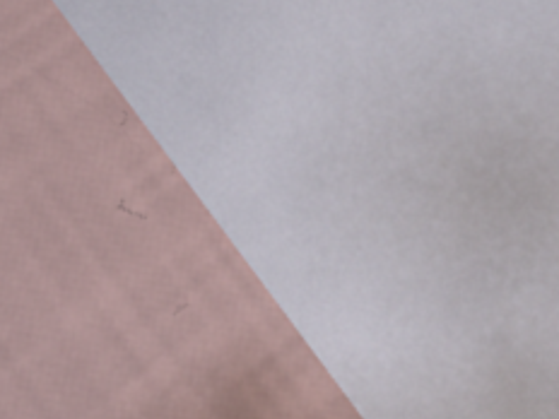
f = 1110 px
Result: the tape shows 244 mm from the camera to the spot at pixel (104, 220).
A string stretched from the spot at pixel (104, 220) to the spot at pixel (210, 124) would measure 32 mm.
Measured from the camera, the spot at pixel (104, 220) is 244 mm away.
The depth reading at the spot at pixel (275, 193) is 247 mm.
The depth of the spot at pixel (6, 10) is 250 mm.
